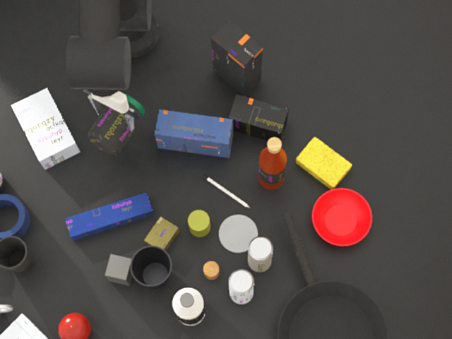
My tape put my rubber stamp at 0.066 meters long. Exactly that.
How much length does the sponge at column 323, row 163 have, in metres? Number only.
0.11
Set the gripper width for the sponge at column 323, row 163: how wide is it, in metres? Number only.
0.08
